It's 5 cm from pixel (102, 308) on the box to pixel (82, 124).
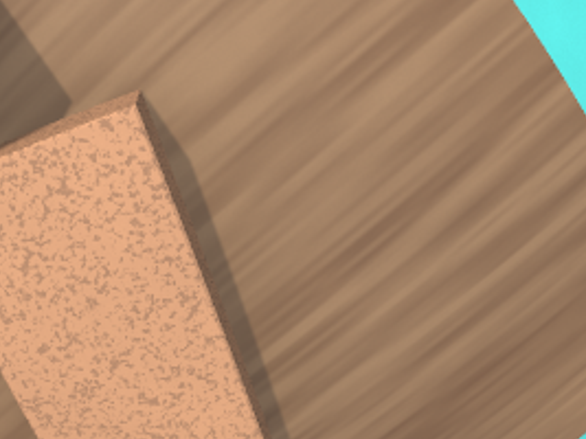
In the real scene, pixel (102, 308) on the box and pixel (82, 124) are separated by 5 cm, point to point.
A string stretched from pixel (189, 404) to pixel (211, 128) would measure 8 cm.
